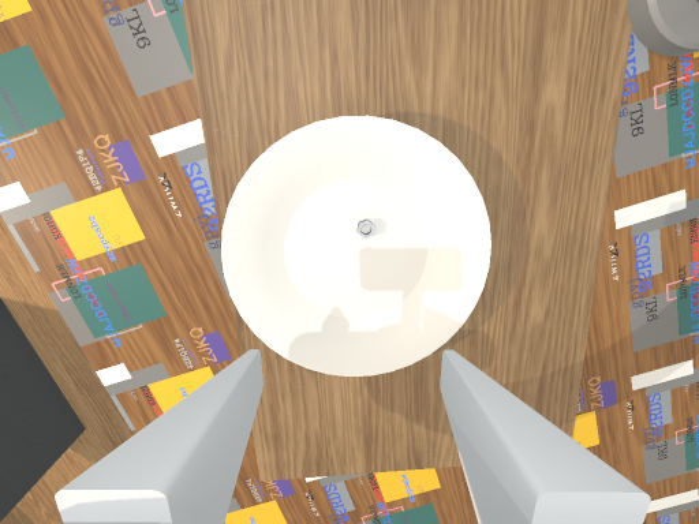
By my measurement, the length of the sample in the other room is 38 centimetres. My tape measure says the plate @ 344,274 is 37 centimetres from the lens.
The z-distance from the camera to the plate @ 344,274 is 37 centimetres.
